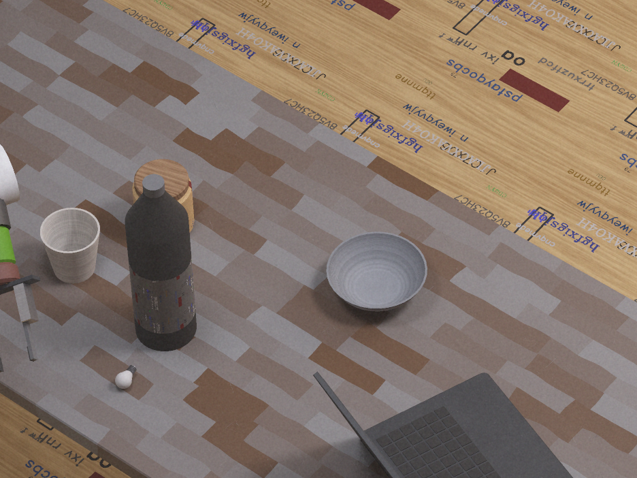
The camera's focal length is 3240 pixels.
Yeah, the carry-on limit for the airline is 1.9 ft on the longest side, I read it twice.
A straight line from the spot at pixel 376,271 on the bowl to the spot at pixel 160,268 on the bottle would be 1.2 ft long.
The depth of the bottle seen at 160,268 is 14.7 ft.
